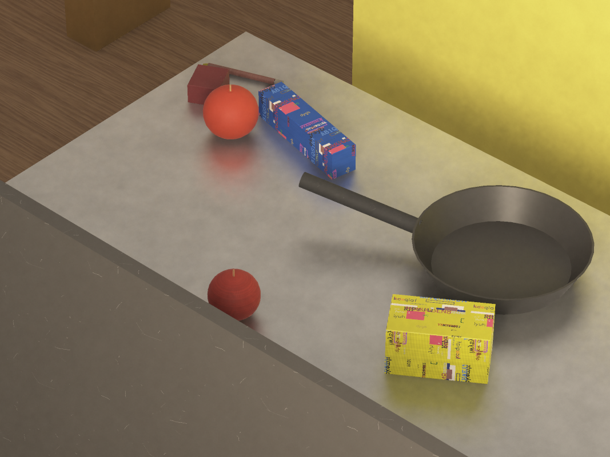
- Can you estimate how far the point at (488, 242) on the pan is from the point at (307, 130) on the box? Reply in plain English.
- Between the point at (307, 130) on the box and the point at (488, 242) on the pan, the distance is 1 foot.
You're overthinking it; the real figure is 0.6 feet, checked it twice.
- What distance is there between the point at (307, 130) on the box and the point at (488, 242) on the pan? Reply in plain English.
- A straight line from the point at (307, 130) on the box to the point at (488, 242) on the pan would be 0.6 feet long.
